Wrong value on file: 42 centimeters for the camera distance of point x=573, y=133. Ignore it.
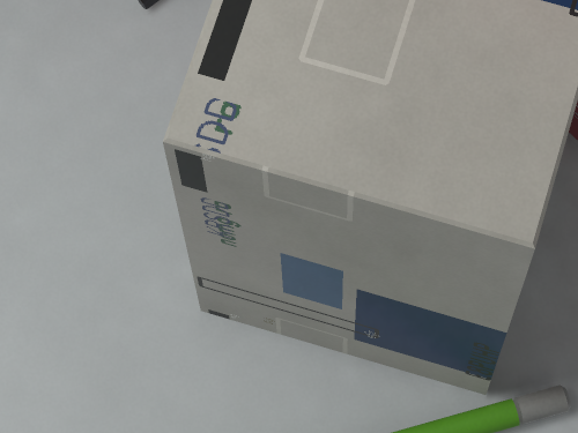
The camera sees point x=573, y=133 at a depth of 54.5 centimeters.
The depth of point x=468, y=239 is 40.8 centimeters.
